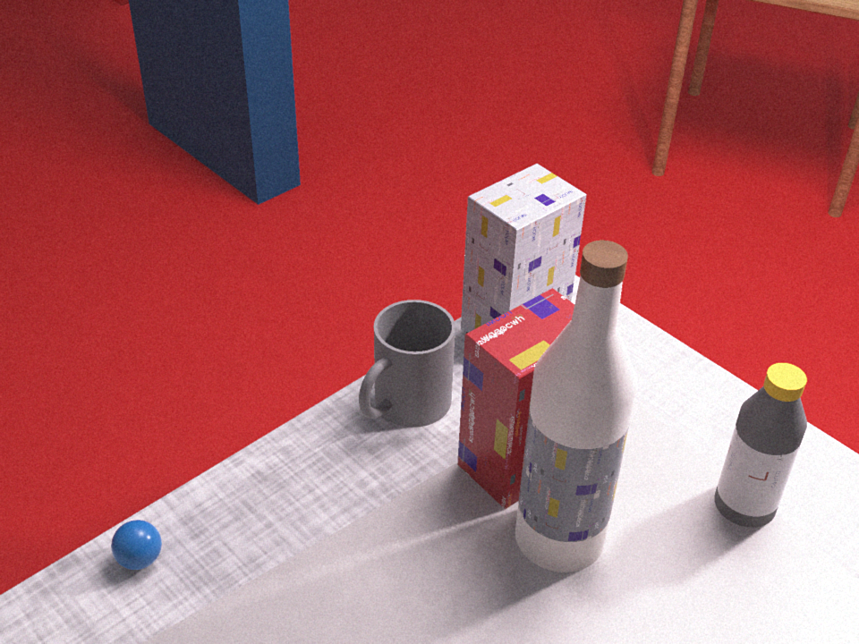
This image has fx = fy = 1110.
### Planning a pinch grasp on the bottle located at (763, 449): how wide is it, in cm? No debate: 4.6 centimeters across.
4.6 centimeters

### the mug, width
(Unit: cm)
6.3 centimeters

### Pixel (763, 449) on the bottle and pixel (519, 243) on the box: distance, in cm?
24.4 centimeters

